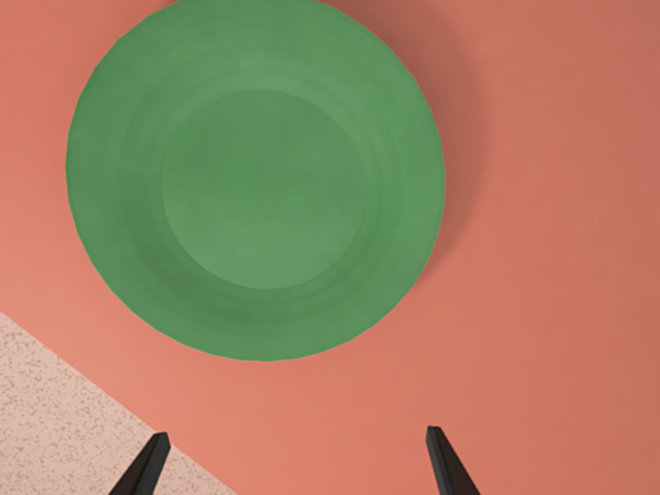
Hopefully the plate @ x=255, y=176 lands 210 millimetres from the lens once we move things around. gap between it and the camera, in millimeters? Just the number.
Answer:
285
